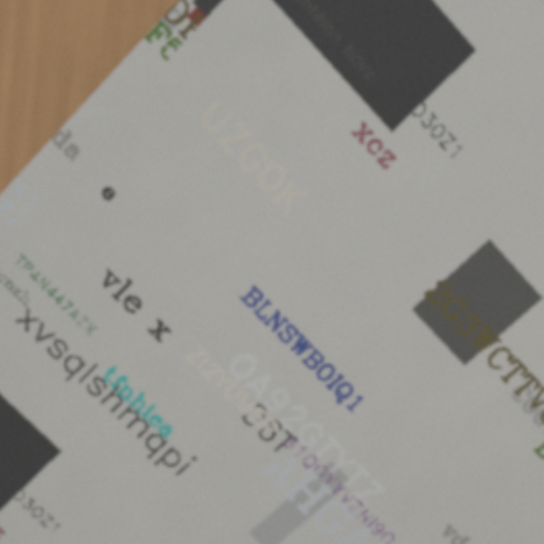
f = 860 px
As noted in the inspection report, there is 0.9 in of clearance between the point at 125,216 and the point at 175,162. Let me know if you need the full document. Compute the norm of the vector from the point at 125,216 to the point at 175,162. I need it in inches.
0.9 in.
